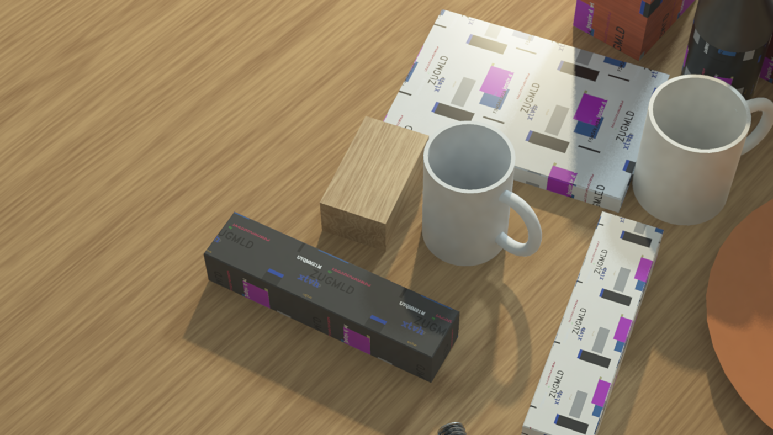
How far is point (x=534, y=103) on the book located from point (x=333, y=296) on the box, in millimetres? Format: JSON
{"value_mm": 255}
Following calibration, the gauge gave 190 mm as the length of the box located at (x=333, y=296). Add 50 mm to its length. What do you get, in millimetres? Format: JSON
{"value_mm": 240}
